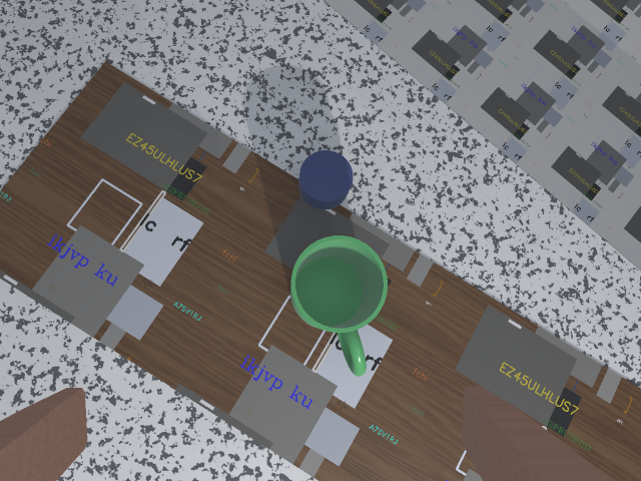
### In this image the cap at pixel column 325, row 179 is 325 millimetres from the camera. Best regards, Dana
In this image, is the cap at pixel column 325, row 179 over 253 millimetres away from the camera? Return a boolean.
true

